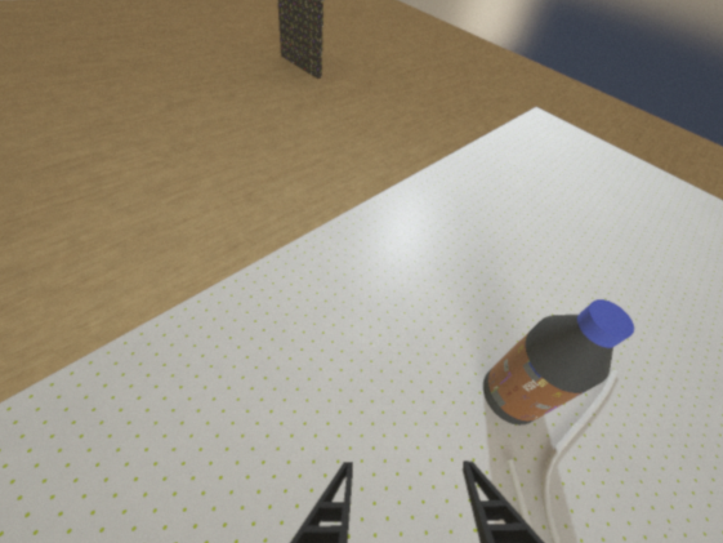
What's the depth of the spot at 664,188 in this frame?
roughly 619 millimeters

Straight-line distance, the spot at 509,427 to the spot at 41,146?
roughly 2495 millimeters

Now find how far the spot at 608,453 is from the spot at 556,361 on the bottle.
roughly 153 millimeters

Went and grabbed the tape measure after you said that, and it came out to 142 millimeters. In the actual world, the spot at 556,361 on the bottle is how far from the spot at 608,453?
142 millimeters

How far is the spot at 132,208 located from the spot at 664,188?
roughly 1821 millimeters

